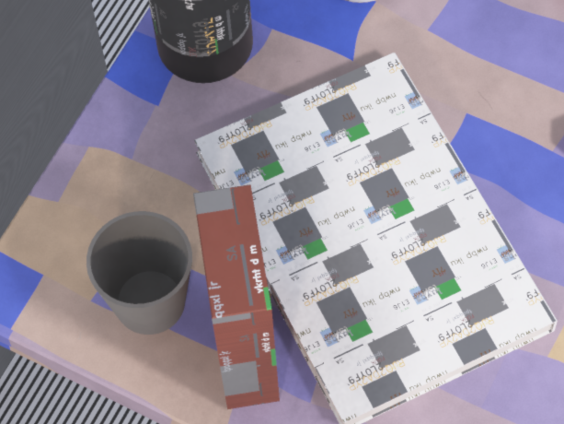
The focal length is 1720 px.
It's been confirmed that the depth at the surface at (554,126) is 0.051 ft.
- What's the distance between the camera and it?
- About 4.3 ft, going by the photo. Is 0.051 ft a typo?
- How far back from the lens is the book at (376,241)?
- Around 4.1 ft.
